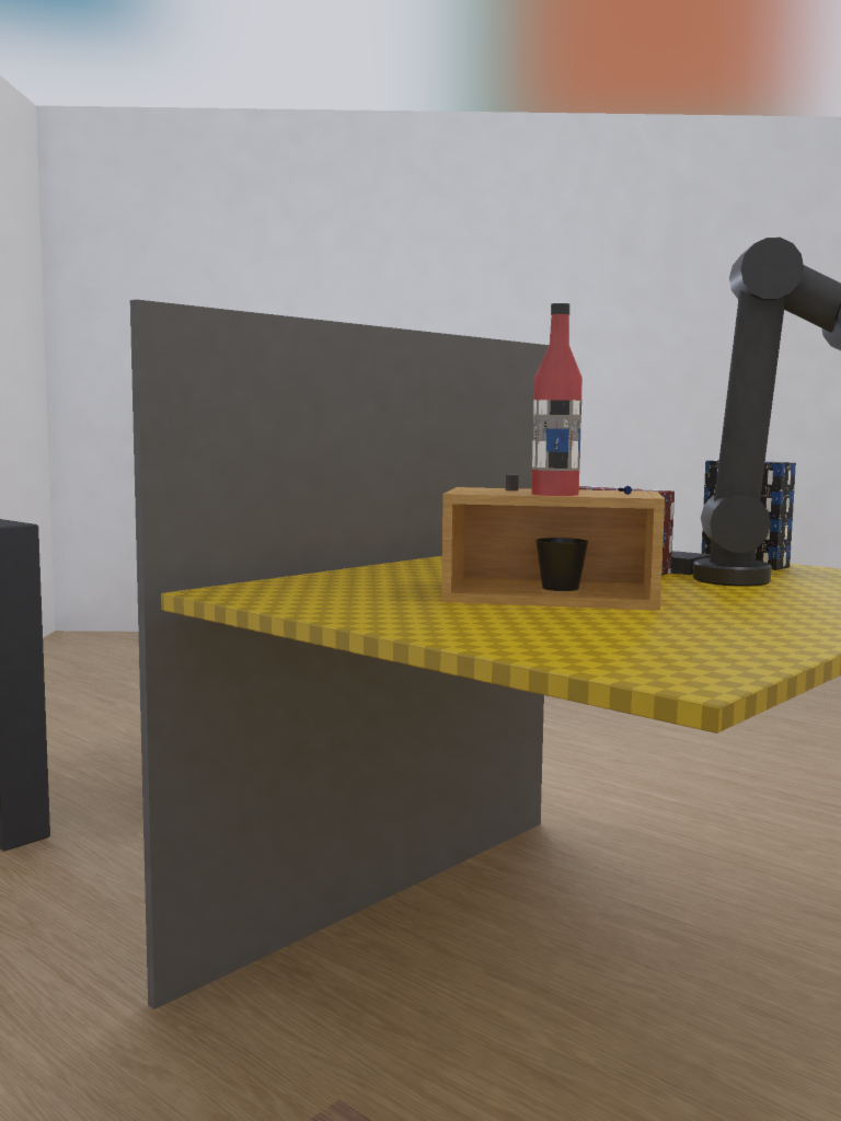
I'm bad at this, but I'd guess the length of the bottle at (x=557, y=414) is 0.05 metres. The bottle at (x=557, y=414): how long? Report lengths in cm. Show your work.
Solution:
Depth ≈ 162.2 cm
Edges: (555, 495), (560, 304)
Span in the image = sqrt((560 - 555)^2 + (495 - 304)^2) = 191 px
Focal length ≈ 1030 px
Actual span = depth * span in the image / focal length = 162.2 * 191 / 1030 = 30.1 cm
